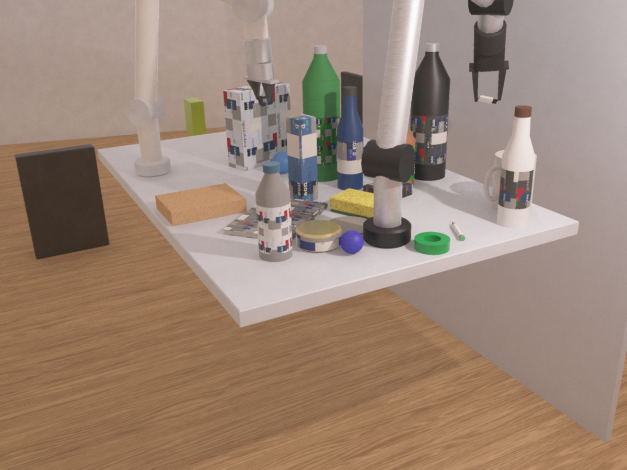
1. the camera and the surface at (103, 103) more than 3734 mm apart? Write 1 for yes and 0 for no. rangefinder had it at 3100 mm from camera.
0
